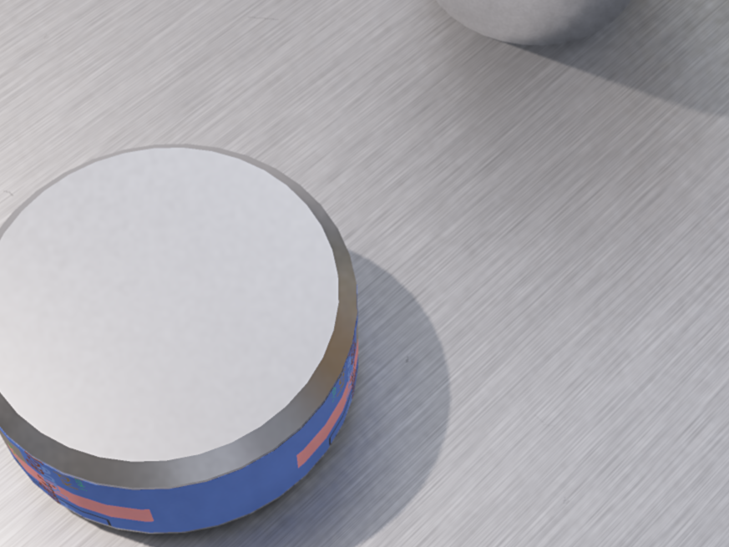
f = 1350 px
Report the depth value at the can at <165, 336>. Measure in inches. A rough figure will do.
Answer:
11 in.
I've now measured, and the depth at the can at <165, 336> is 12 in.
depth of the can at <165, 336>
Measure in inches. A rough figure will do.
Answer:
12 in.
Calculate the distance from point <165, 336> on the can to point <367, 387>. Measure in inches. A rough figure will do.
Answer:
2 in.
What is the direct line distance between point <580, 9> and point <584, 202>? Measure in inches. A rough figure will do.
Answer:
2 in.
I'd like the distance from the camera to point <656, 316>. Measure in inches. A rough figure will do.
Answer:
14 in.
